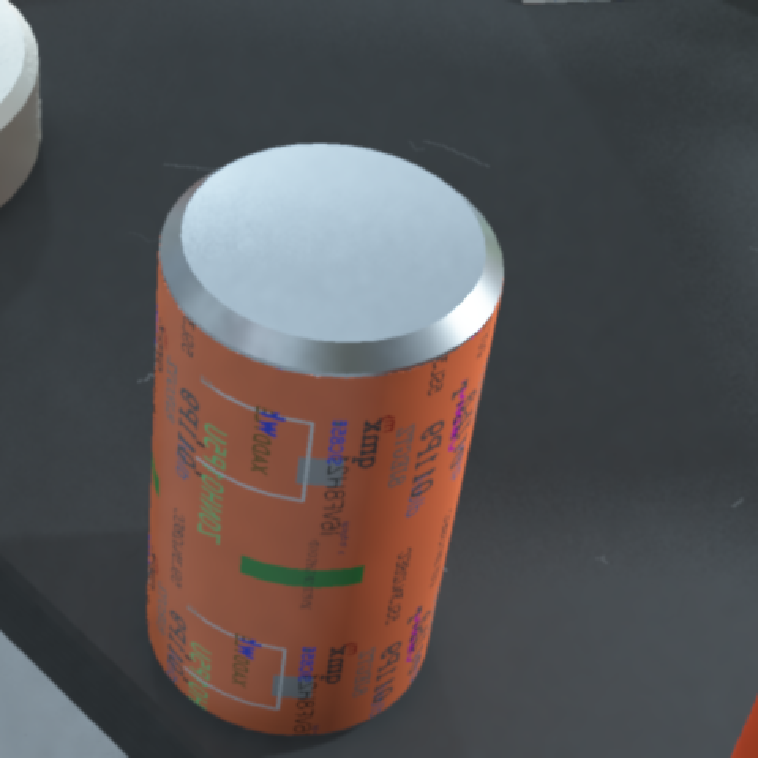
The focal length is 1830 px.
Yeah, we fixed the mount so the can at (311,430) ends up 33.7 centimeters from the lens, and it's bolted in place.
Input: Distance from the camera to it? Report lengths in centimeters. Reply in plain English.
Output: 33.7 centimetres from the camera.
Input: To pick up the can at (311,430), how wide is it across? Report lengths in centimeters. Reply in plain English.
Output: 6.3 centimetres
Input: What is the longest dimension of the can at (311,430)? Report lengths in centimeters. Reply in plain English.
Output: It's 13.1 centimetres long.
